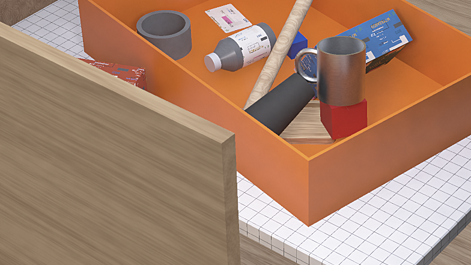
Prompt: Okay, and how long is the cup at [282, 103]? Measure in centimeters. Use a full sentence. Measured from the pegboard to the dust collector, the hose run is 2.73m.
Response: The true length of the cup at [282, 103], not its pixel size, is 10 centimetres.

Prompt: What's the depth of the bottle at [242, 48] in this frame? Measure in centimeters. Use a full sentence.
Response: Along the camera's viewing axis, the bottle at [242, 48] is 202 centimetres out.

